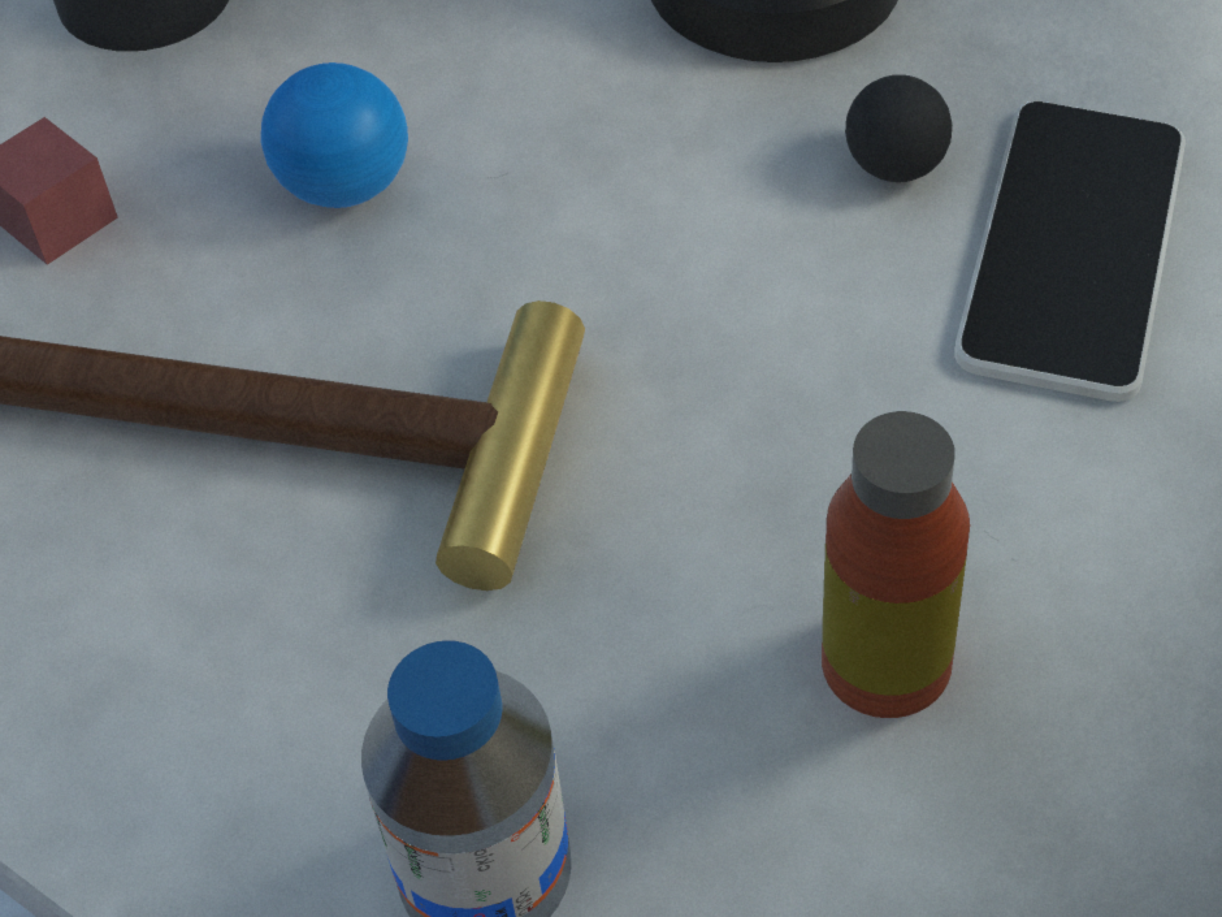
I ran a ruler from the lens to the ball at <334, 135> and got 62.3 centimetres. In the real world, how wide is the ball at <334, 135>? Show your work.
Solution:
Distance from the camera = 62.3 cm (as stated)
Edge pixels: (282, 83), (385, 186)
Size in the image = √((385 - 282)² + (186 - 83)²) = 146 px
Focal length ≈ 2090 px
Real size = distance from the camera · size in the image / focal length = 62.3 · 146 / 2090 = 4.4 cm
